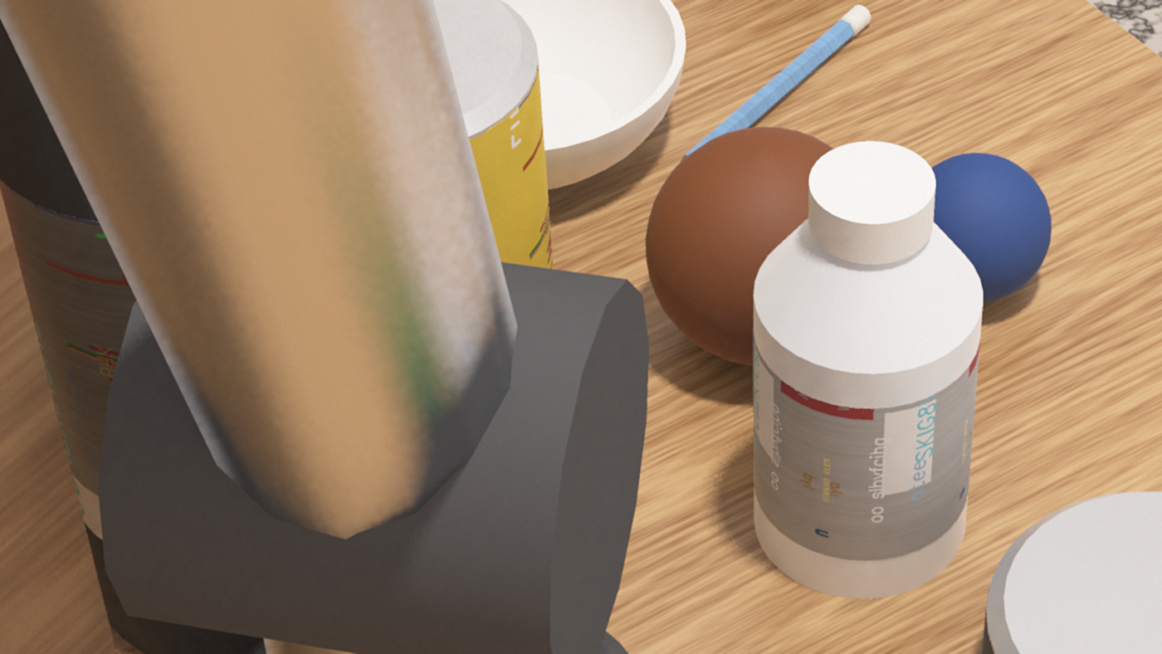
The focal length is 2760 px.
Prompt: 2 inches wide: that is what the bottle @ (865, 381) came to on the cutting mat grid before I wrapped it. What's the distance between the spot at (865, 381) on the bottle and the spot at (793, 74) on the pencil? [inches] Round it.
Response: approximately 8 inches

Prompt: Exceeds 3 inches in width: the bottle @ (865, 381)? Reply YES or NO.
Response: NO

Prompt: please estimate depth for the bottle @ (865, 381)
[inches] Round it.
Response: approximately 24 inches

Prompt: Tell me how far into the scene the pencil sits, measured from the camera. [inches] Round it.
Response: approximately 32 inches

